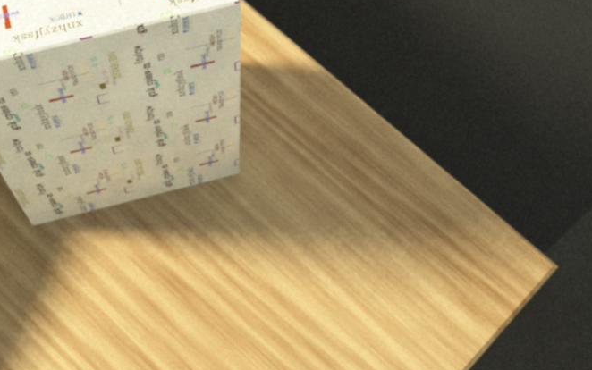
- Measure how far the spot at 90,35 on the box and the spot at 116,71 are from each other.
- 2.9 centimetres
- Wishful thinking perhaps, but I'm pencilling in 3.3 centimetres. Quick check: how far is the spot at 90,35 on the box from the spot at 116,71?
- 2.9 centimetres
